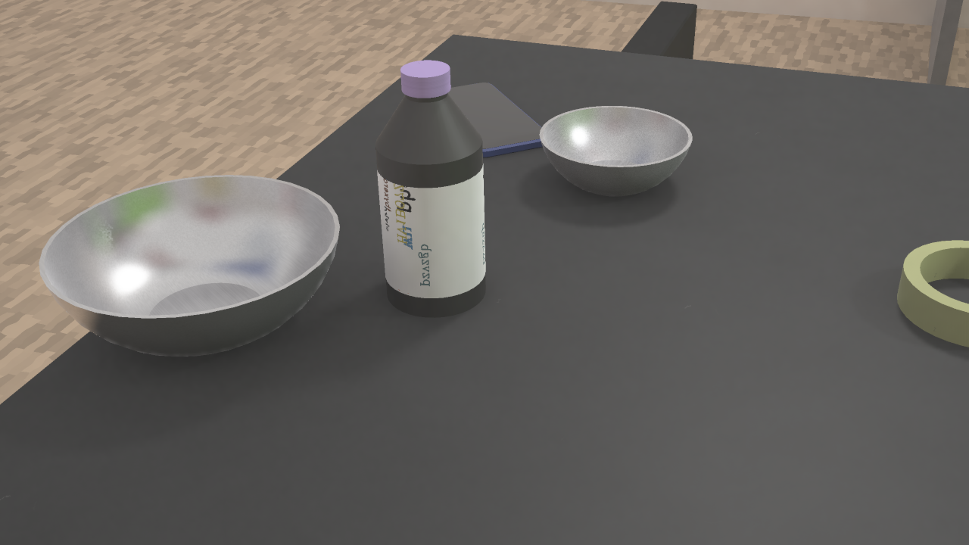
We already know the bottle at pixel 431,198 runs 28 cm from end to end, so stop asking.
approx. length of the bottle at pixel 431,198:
28 cm
